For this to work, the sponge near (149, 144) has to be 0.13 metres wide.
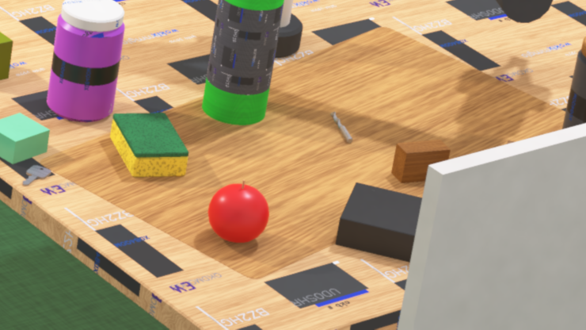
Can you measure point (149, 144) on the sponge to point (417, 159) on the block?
~0.32 metres
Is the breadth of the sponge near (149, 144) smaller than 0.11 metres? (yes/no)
yes
